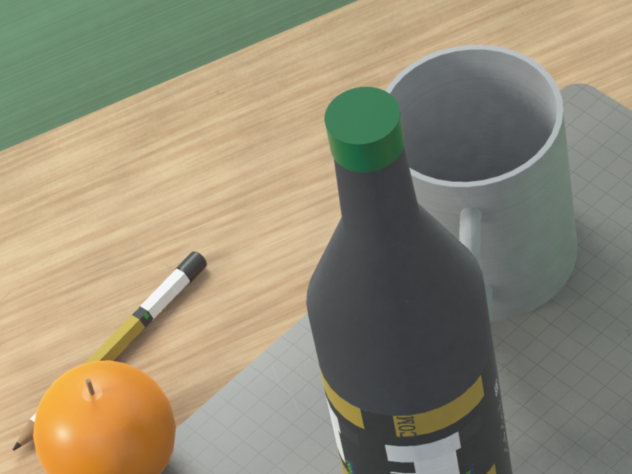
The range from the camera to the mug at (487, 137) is 149 centimeters.
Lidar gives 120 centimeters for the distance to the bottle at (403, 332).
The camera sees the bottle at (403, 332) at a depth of 120 centimeters.
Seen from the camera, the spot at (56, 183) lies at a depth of 154 centimeters.
